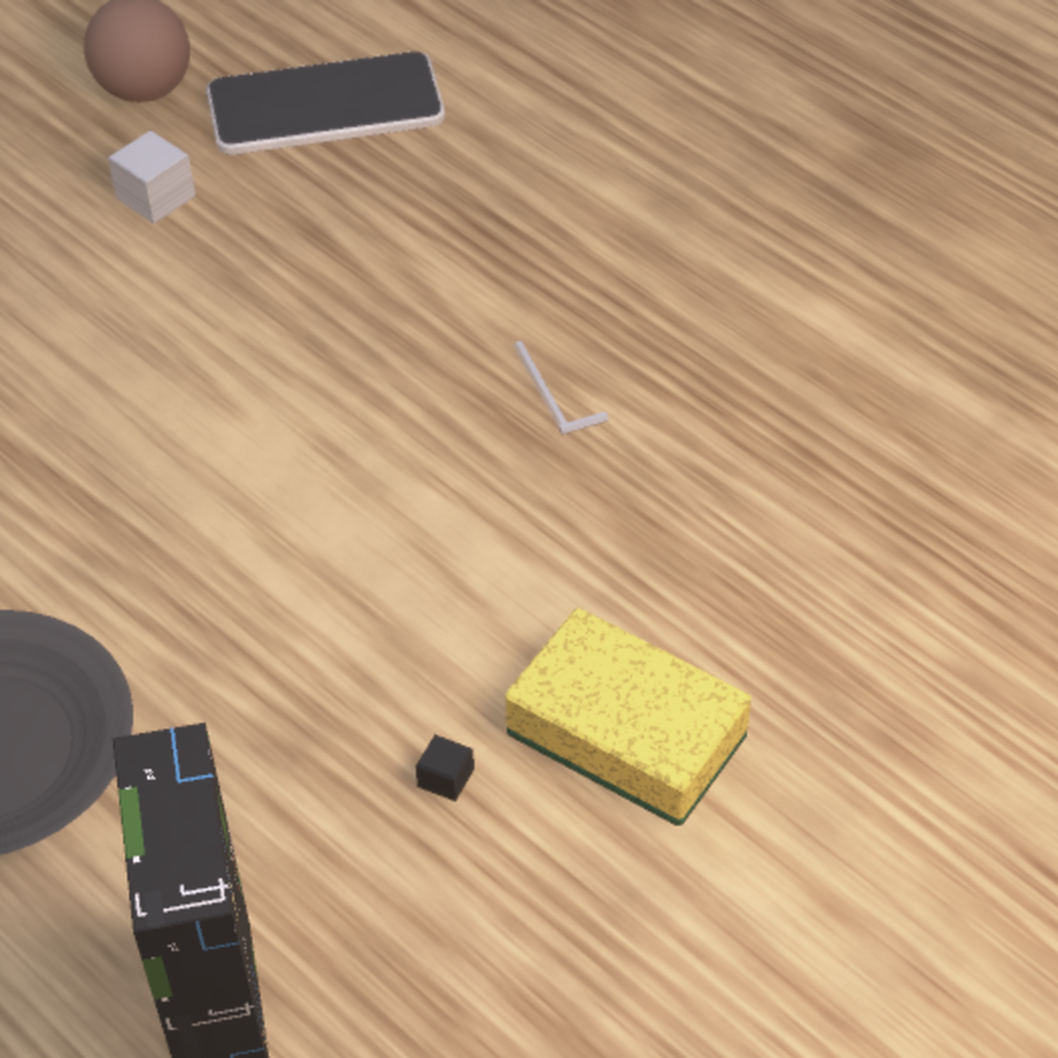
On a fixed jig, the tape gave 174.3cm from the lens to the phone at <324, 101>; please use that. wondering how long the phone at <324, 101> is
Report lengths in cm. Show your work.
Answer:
Distance from the camera = 174.3 cm (as stated)
Endpoints: (212, 118), (436, 86)
Apparent span = √((436 - 212)² + (118 - 86)²) = 226 px
Focal length ≈ 2200 px
Actual span = distance from the camera · apparent span / focal length = 174.3 · 226 / 2200 = 17.9 cm
